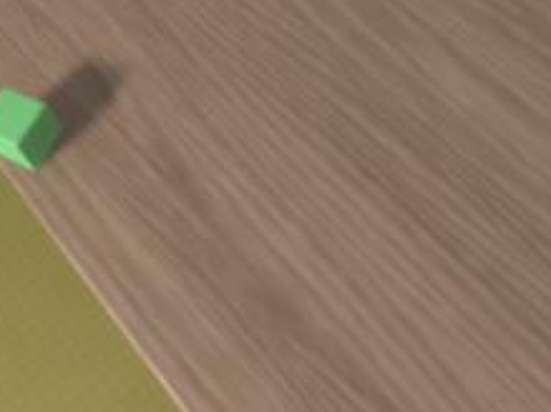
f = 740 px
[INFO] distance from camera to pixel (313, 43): 0.344 m
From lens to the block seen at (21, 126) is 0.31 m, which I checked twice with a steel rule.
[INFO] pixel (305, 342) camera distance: 0.289 m
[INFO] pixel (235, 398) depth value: 0.281 m
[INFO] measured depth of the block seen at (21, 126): 0.31 m
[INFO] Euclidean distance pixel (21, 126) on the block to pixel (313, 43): 0.136 m
